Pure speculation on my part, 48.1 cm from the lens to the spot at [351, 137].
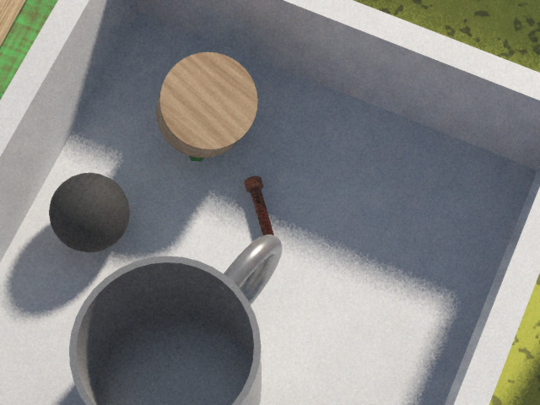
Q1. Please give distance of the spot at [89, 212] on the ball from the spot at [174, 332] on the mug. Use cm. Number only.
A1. 7.3

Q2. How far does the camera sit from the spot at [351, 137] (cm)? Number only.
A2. 64.8

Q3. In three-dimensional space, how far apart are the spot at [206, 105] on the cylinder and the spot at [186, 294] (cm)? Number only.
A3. 9.3

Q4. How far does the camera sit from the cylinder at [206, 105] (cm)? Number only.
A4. 59.9

